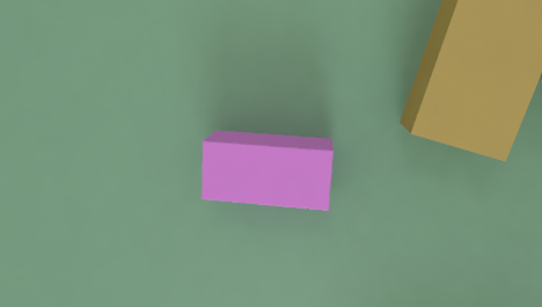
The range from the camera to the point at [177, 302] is 29.3 cm.
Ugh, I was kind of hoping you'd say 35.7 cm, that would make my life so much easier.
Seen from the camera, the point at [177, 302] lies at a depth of 29.3 cm.
